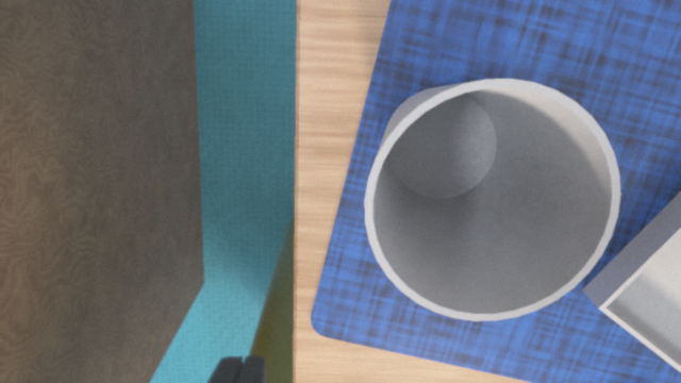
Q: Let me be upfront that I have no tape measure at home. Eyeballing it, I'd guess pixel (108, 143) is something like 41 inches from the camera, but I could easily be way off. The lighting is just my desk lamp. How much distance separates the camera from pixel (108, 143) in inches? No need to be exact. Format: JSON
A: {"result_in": 25}
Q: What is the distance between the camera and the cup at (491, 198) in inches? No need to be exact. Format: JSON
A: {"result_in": 11}
